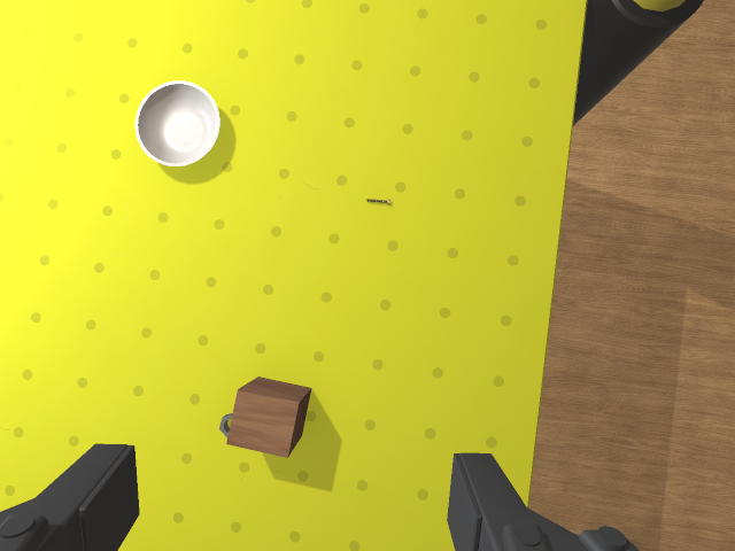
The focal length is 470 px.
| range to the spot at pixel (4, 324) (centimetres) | 46.6 |
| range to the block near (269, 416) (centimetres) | 38.7 |
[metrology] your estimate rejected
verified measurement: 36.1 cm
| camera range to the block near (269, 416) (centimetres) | 36.1 |
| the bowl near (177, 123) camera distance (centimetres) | 42.8 |
